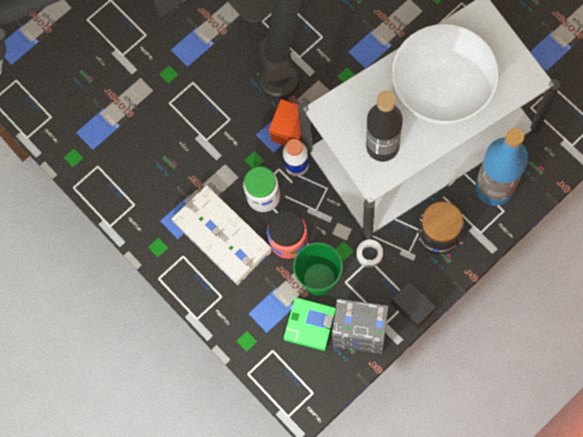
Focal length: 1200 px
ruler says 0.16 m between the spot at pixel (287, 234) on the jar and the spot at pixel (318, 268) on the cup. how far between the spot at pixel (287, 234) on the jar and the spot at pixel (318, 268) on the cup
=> 0.16 m.
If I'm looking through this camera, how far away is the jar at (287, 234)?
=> About 3.06 m.
